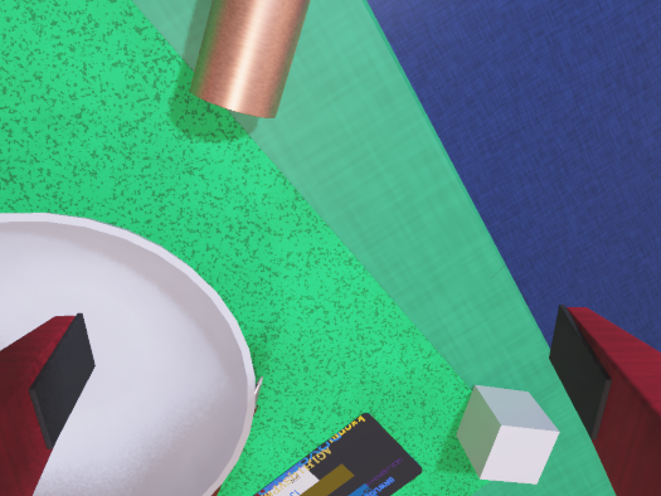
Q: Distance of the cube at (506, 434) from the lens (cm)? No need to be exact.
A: 28 cm
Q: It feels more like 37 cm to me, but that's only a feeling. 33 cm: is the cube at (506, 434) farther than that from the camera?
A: no
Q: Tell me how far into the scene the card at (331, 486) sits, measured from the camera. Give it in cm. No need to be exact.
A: 32 cm
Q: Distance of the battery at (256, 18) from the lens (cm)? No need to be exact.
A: 19 cm
